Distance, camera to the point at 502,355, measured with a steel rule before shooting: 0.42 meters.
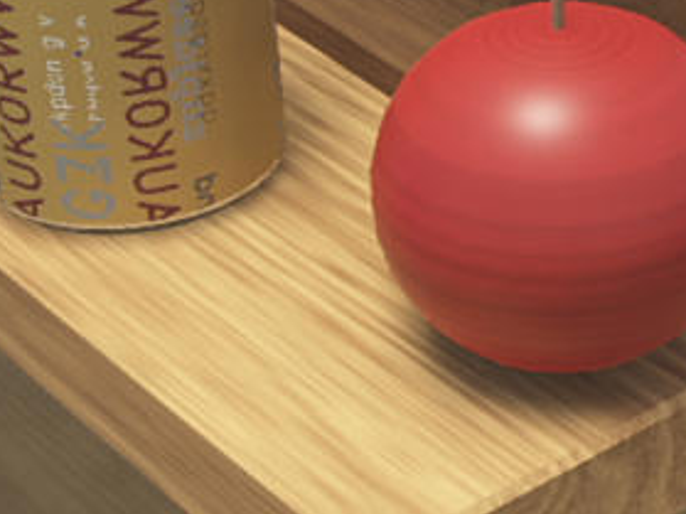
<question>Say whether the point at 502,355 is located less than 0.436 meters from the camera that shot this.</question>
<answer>Yes.</answer>
